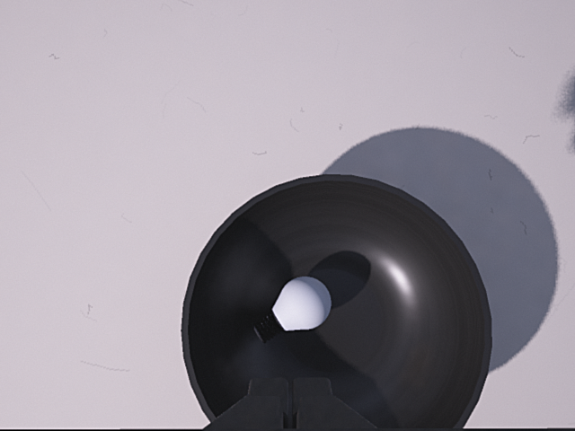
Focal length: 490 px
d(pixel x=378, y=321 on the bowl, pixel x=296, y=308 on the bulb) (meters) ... 0.049
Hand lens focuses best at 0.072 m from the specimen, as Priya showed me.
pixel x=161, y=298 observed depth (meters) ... 0.258
